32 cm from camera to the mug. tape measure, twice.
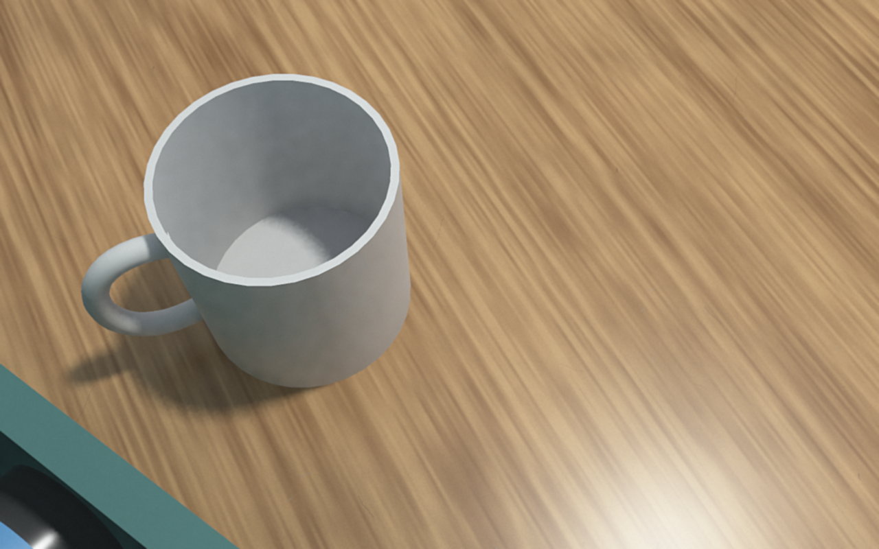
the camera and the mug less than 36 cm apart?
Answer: yes
